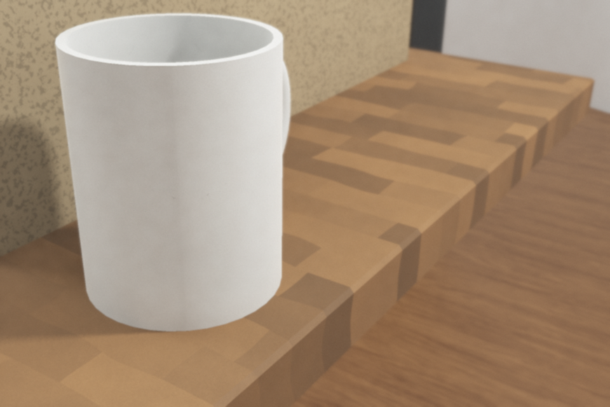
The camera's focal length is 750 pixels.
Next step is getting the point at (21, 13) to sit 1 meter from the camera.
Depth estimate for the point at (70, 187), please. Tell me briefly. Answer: Roughly 0.335 meters.
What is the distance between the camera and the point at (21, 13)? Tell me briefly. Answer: Approximately 0.291 meters.
